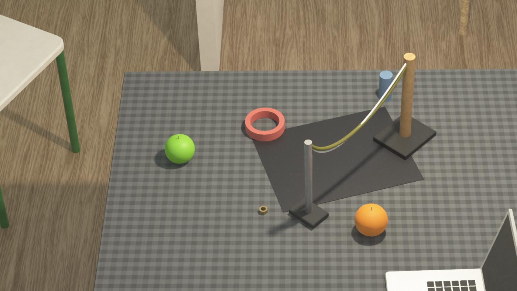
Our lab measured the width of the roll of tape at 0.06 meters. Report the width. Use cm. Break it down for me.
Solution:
Physical size ≈ 6.0 cm (given)
No estimate is needed, so the answer is 6.0 cm.
